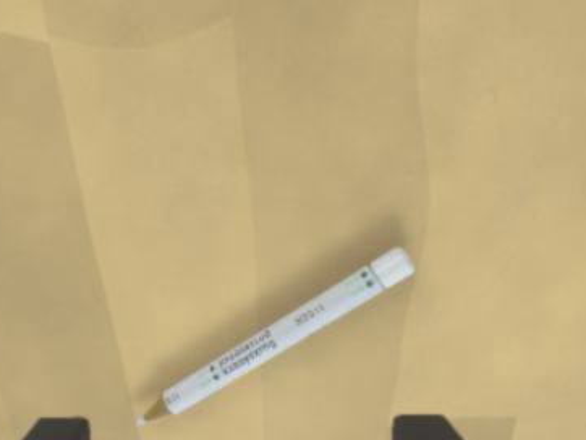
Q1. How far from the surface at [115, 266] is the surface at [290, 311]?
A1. Roughly 5.3 cm.

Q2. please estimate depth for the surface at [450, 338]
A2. Roughly 16.5 cm.

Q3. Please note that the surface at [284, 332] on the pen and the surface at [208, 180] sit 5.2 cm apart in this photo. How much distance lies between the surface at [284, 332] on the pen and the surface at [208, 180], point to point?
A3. 5.2 cm.

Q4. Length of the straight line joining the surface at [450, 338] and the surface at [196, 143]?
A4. Roughly 10.4 cm.

